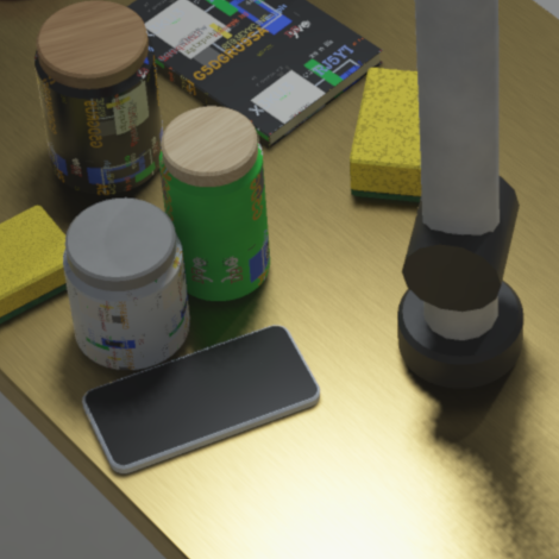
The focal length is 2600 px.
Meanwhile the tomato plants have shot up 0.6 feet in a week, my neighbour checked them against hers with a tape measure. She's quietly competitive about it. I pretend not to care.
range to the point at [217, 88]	6.6 feet
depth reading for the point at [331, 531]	5.8 feet
